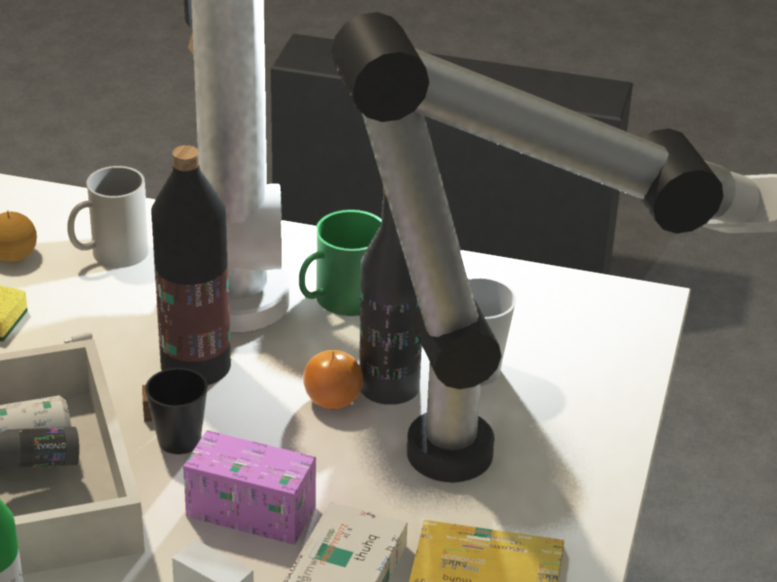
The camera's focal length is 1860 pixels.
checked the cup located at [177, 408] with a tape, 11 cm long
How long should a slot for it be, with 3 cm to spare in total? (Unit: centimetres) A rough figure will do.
14 cm
